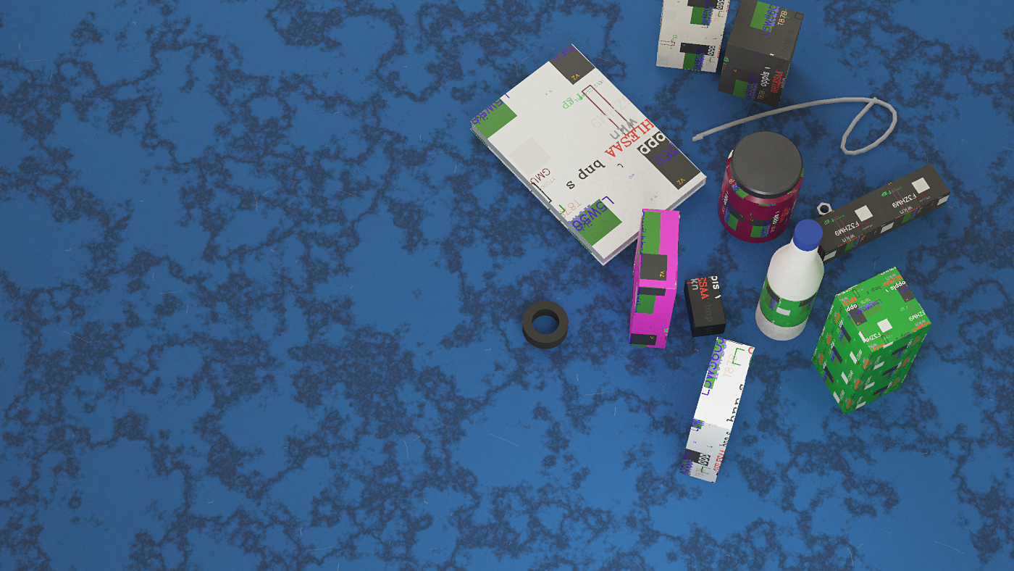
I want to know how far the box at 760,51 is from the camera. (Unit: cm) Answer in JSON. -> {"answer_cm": 247}
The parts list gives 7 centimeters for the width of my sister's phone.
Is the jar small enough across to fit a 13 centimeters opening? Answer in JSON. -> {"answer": true}
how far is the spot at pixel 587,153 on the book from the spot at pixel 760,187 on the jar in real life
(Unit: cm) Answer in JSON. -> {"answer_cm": 24}
